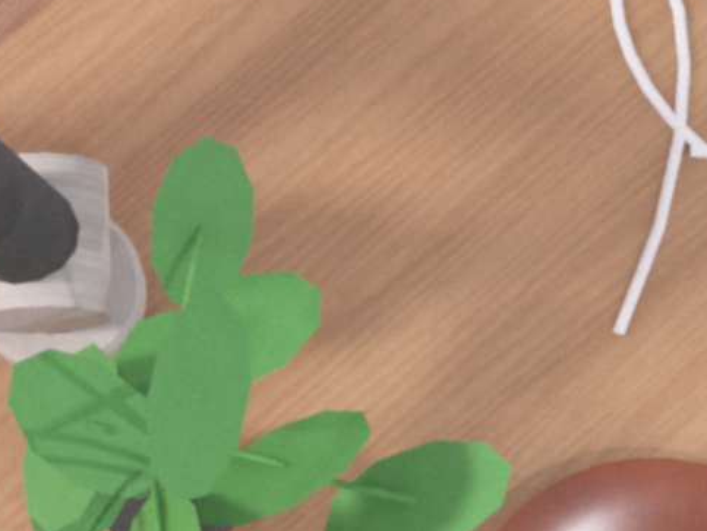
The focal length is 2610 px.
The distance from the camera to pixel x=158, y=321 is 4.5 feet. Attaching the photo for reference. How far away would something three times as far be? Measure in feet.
13.5 feet

